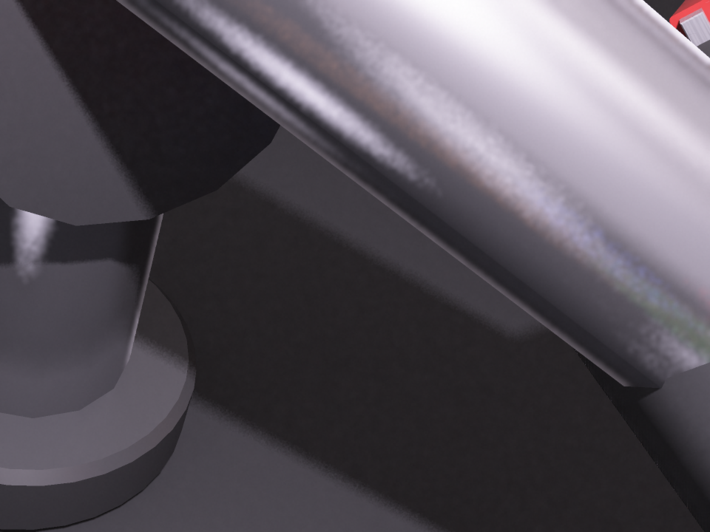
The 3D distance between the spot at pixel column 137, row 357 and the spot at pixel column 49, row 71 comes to 183 mm.
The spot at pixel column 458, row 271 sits 620 mm from the camera.
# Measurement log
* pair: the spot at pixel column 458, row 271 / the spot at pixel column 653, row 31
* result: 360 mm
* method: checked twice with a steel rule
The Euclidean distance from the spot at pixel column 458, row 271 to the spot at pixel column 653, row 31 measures 360 mm.
